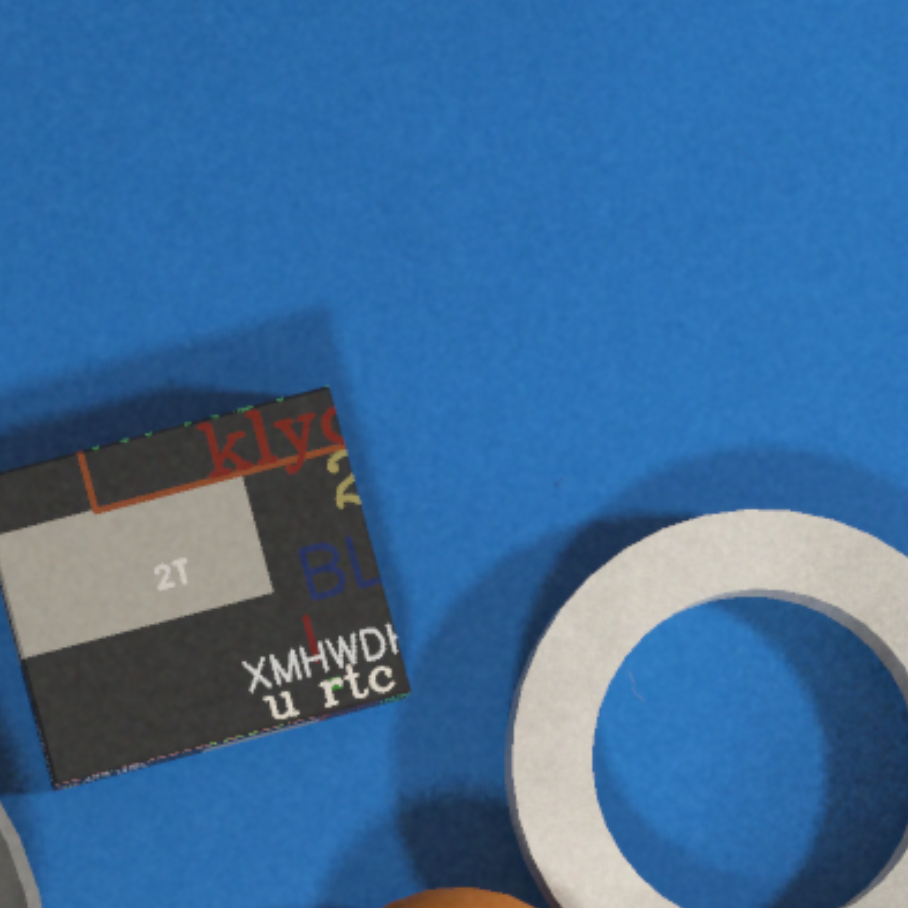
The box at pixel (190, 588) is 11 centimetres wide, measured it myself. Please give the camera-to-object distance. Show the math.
Physical size = 11.0 cm (given)
Edge pixels: (11, 636), (370, 541)
Size in the image = sqrt((370 - 11)**2 + (636 - 541)**2) = 371 px
Focal length ~ 7660 px
Depth = focal length * physical size / size in the image = 7660 * 11.0 / 371 = 227.1 cm
